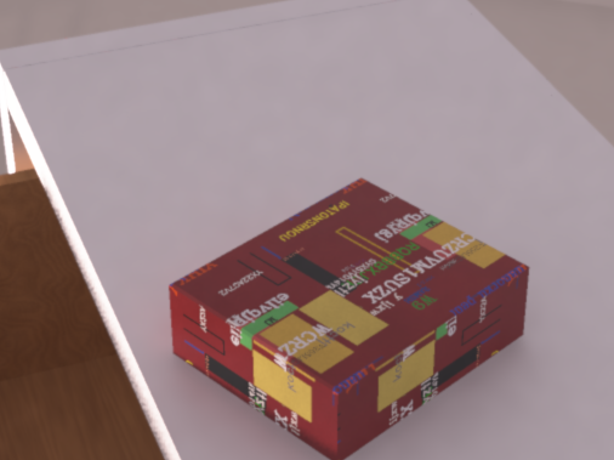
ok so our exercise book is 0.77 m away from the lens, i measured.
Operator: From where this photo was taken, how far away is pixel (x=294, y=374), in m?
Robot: about 0.47 m
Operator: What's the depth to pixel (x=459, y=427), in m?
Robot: about 0.487 m
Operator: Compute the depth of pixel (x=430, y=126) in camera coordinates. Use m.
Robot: about 0.628 m
